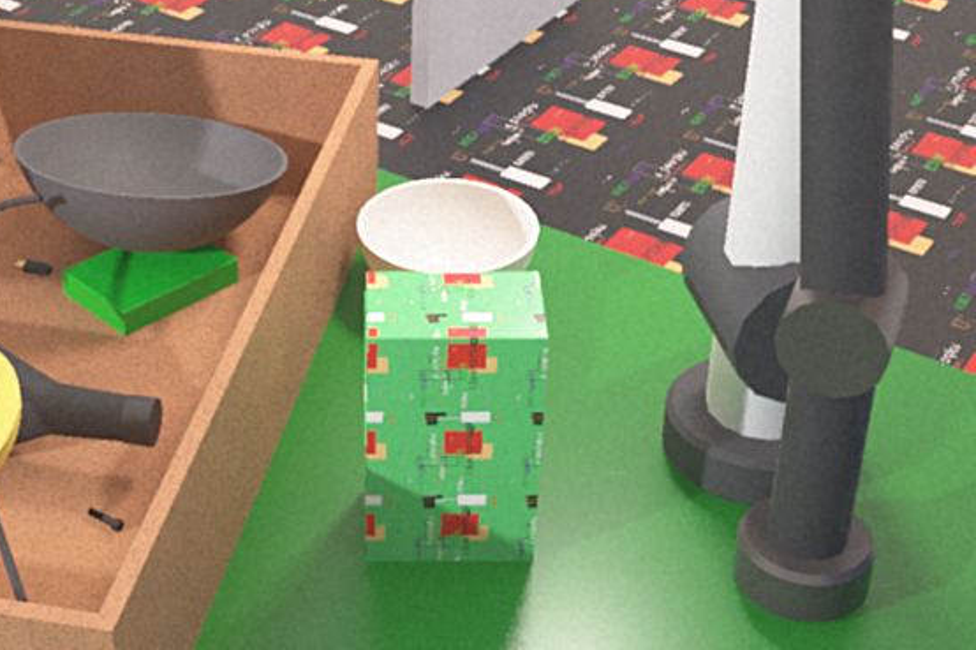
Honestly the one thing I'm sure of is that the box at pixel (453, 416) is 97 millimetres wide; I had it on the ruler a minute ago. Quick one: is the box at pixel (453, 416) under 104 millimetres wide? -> Yep.
